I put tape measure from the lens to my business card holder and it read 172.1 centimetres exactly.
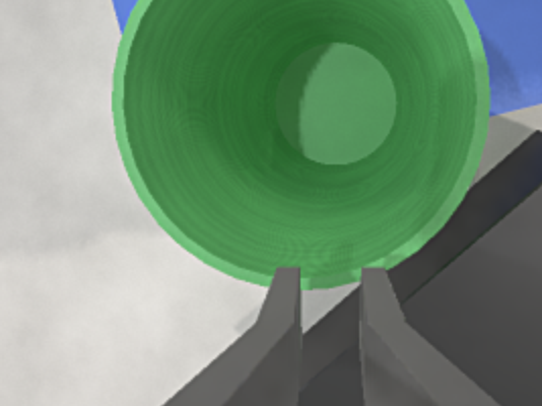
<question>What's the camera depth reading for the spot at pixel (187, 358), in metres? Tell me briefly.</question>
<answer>That's 0.263 m.</answer>
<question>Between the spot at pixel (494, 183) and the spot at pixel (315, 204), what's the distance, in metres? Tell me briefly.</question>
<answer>About 0.082 m.</answer>
